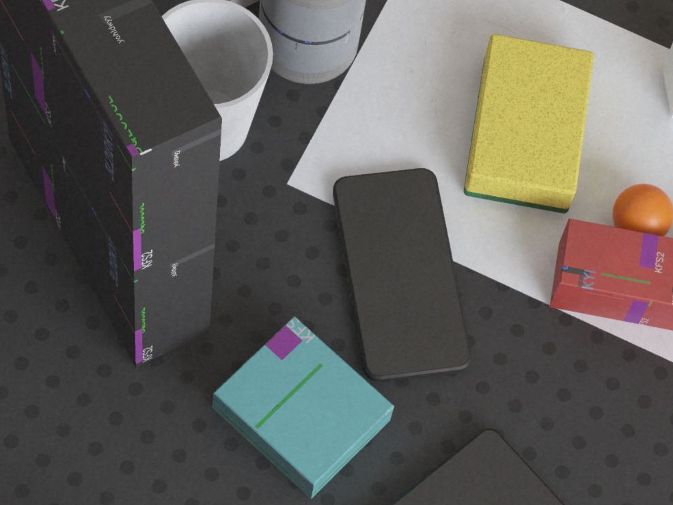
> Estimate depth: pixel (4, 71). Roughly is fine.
Roughly 136 cm
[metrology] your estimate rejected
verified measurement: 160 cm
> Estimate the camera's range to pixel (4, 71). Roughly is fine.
160 cm
